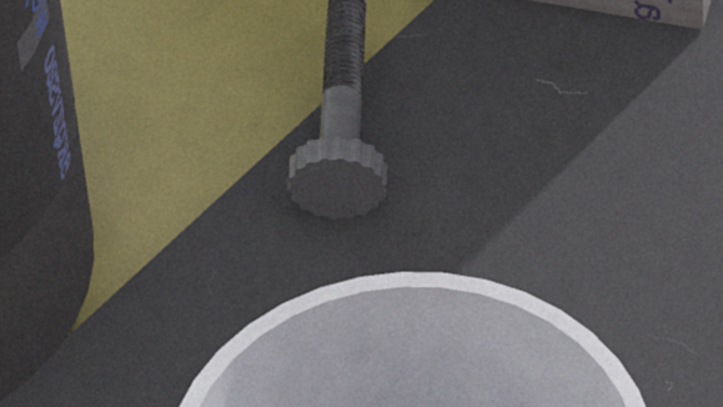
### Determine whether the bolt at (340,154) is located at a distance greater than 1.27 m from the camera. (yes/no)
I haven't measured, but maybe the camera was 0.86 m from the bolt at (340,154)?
No

